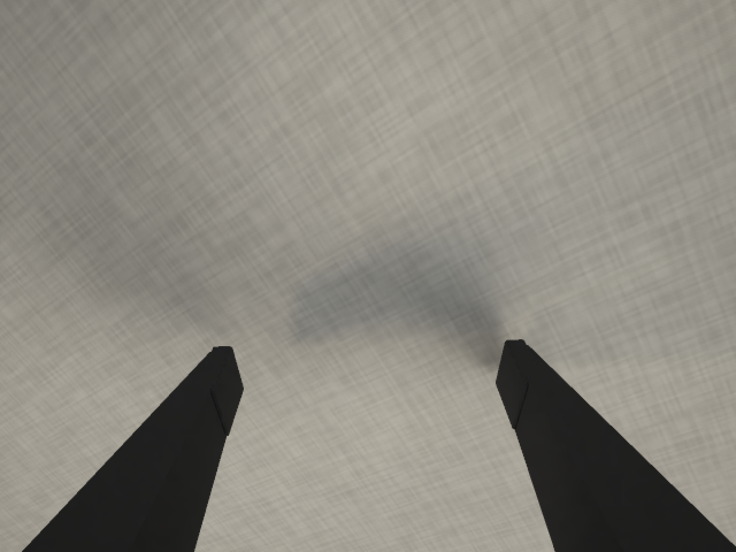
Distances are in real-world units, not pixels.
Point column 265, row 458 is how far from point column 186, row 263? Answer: It's about 9.1 centimeters.
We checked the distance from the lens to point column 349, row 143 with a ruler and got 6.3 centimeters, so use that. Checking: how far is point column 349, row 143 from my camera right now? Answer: 6.3 centimeters, going by the figure you gave.
